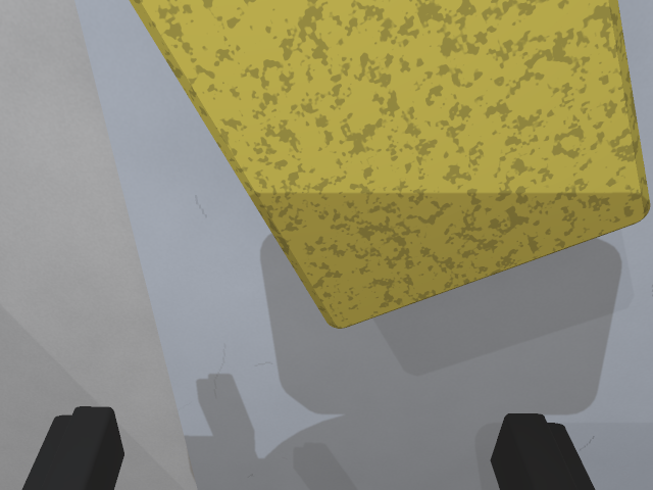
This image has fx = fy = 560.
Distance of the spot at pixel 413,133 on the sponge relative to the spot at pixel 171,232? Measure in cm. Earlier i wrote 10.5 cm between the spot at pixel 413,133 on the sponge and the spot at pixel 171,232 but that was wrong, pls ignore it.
7.5
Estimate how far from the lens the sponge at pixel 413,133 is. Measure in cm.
9
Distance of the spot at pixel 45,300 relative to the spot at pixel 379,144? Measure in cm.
11.1
